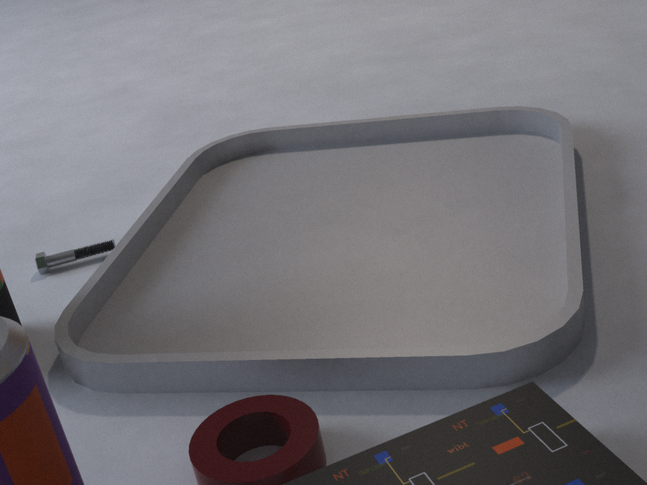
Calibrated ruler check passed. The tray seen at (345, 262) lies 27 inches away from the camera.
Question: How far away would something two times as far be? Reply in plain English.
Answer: Going by the figure you gave, it's 54 inches.

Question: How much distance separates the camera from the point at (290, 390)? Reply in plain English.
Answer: Measured from the camera, the point at (290, 390) is 22 inches away.

